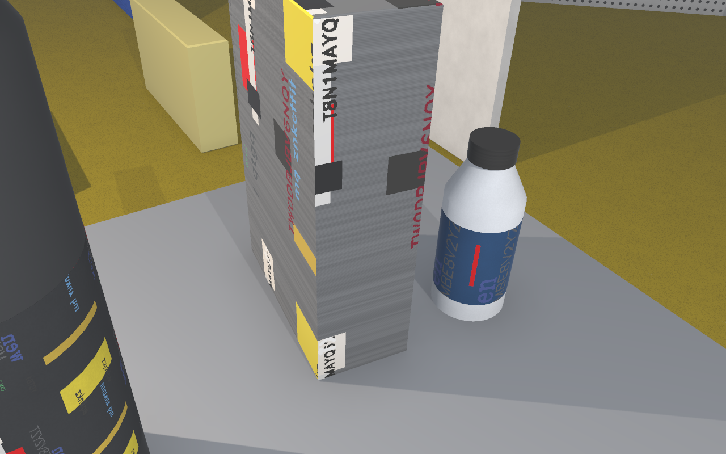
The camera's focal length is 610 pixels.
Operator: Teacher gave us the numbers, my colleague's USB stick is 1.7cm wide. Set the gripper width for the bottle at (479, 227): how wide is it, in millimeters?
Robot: Approximately 50 millimetres.
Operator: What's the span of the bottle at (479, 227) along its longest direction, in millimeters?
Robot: Approximately 131 millimetres.
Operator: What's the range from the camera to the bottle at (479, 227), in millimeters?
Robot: Approximately 371 millimetres.
